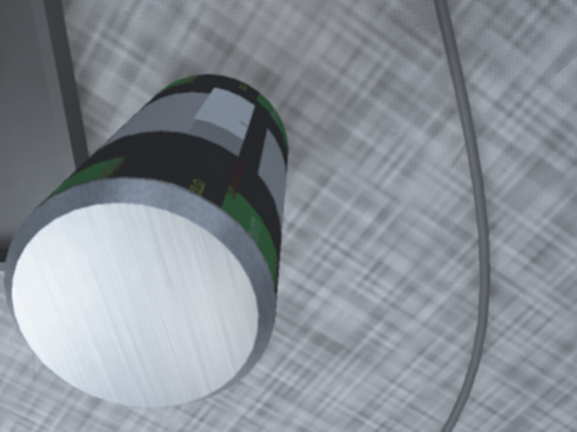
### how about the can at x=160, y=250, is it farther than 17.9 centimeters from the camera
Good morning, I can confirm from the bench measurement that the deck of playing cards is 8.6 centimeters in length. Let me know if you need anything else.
No

